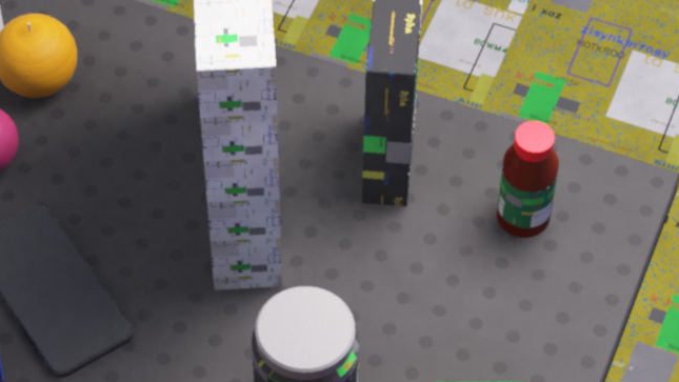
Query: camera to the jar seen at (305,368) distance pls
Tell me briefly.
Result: Approximately 1.45 m.
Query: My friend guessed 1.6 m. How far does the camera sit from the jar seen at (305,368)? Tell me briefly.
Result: Somewhere near 1.45 m.
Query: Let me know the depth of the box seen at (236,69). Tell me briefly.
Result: 1.4 m.
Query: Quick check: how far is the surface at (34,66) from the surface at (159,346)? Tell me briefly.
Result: Close to 0.27 m.
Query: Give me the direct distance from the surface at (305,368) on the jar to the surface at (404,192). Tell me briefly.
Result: approx 0.26 m
